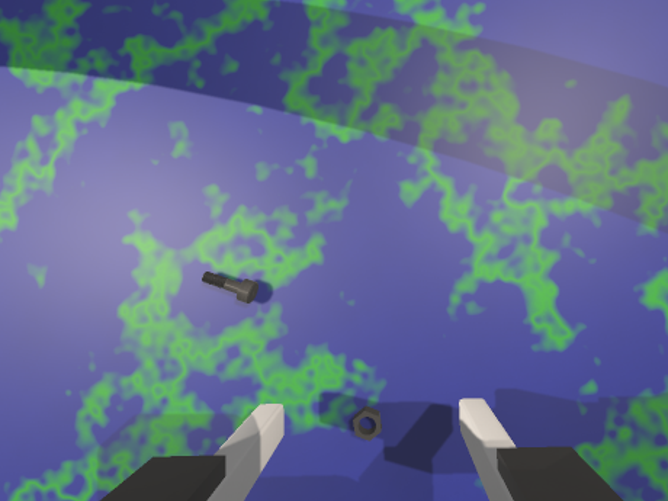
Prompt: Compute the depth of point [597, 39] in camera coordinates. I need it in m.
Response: 0.171

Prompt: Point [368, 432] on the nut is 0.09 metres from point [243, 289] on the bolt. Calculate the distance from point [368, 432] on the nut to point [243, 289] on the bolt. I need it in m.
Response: 0.09

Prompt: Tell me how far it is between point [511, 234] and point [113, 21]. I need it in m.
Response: 0.231

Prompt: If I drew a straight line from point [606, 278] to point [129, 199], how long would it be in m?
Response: 0.24

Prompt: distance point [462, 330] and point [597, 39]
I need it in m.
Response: 0.159

